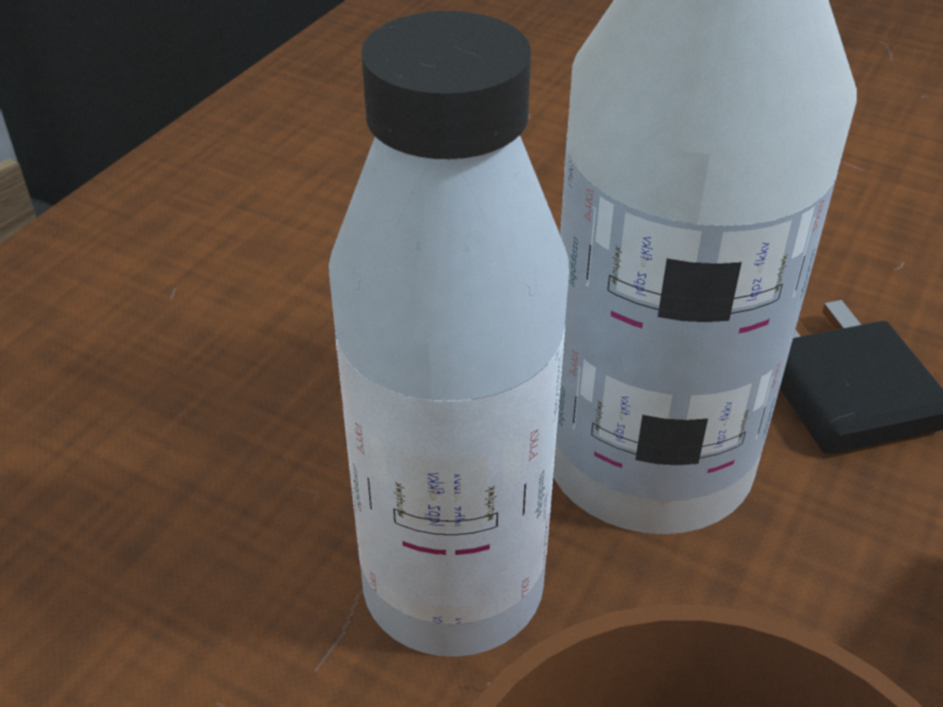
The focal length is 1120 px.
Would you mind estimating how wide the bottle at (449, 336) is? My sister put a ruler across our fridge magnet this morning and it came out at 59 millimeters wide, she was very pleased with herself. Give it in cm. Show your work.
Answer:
Depth: about 23.0 cm
Edges: (335, 333), (564, 333)
Apparent span = 564 - 335 = 229 px
Real span = depth * apparent span / focal length = 23.0 * 229 / 1120 = 4.7 cm
